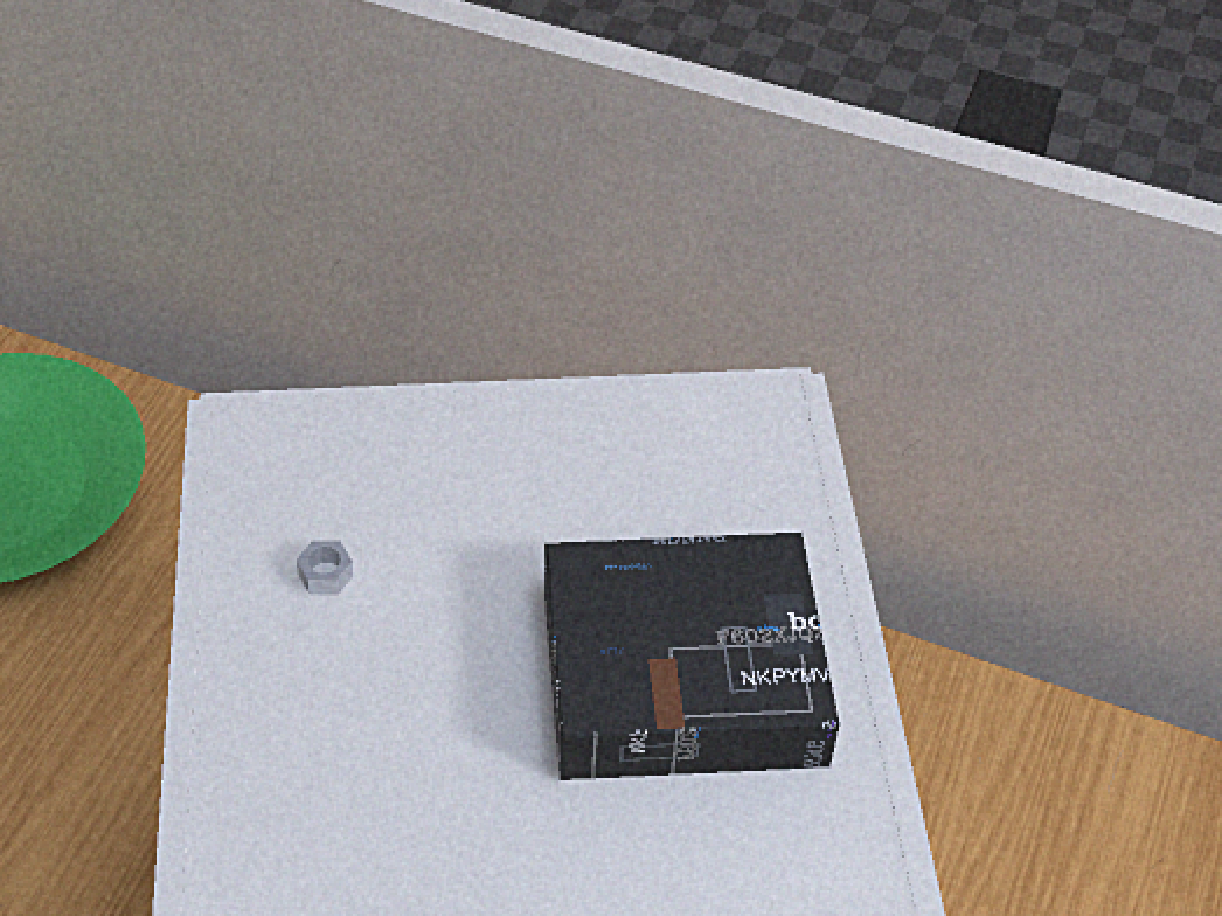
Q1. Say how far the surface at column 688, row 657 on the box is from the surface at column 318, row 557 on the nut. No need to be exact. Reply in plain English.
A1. It's about 13 centimeters.

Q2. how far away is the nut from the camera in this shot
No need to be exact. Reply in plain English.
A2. I'd say 66 centimeters.

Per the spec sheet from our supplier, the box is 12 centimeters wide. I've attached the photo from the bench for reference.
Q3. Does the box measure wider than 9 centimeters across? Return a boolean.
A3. true

